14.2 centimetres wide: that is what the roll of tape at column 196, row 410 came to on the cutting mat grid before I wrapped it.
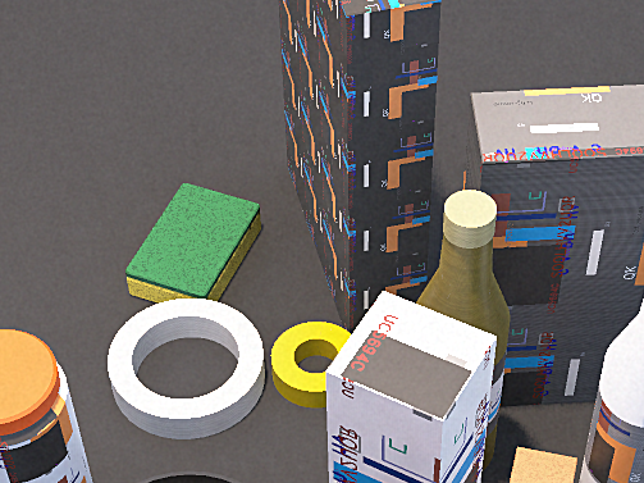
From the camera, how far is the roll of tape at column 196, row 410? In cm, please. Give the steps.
Physical span = 14.2 cm (given)
Opposite edges: (111, 379), (263, 357)
Apparent span = √((263 - 111)² + (379 - 357)²) = 154 px
Focal length ≈ 1490 px
Depth = focal length · physical span / apparent span = 1490 · 14.2 / 154 = 137.4 cm
